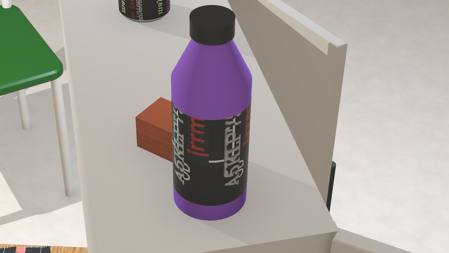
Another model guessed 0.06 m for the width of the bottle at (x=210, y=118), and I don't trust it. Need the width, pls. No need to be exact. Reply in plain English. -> Approximately 0.05 m.
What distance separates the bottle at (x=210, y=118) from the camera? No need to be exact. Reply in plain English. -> 0.55 m or so.
